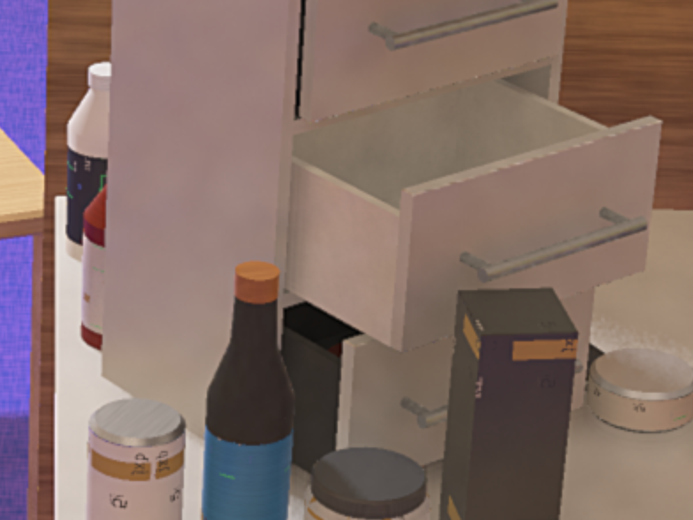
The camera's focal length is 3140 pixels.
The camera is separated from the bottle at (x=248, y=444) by 211 centimetres.
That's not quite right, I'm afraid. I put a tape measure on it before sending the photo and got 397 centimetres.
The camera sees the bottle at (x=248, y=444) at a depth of 397 centimetres.
